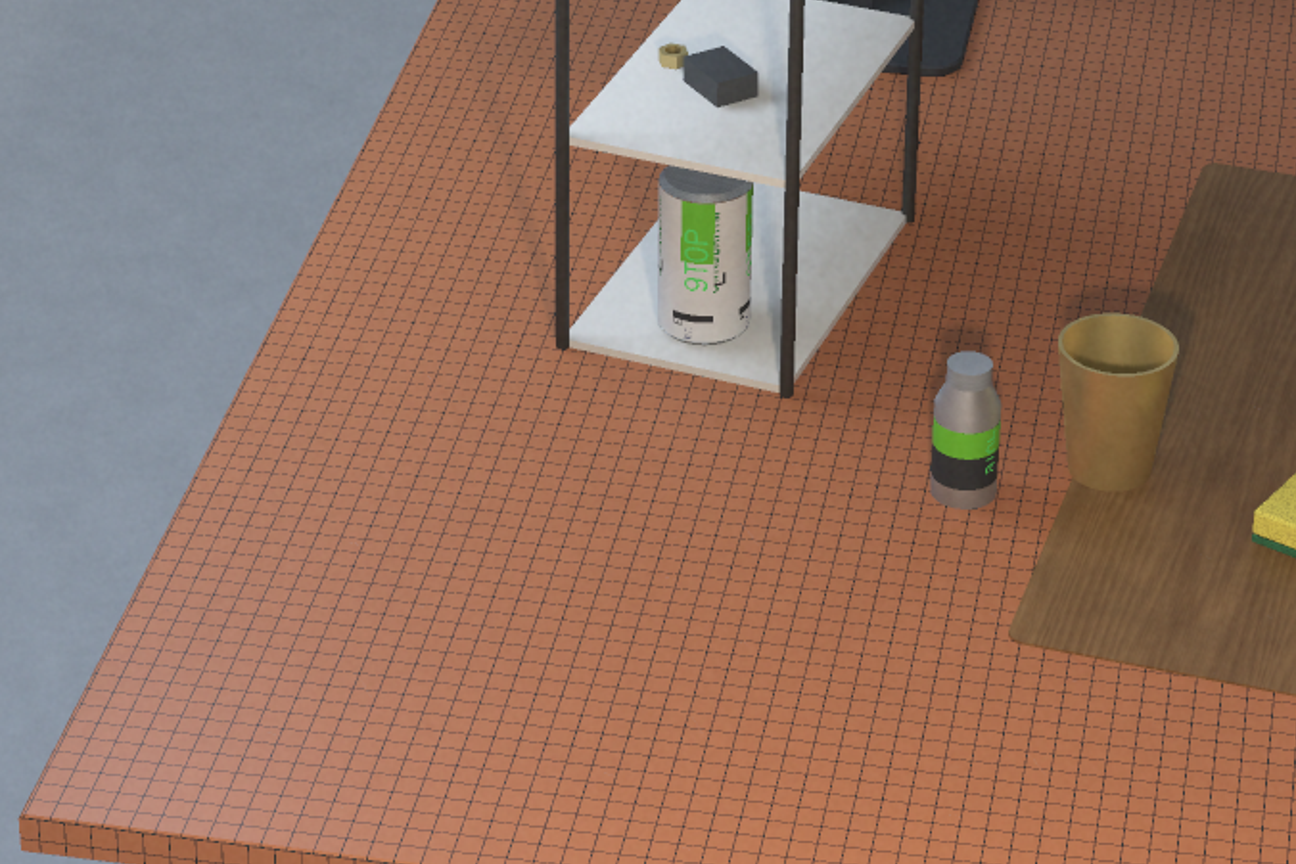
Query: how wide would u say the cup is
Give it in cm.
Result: 7 centimetres
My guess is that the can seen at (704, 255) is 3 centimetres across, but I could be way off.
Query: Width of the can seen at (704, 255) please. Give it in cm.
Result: 6 centimetres
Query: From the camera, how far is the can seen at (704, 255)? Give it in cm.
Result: 290 centimetres
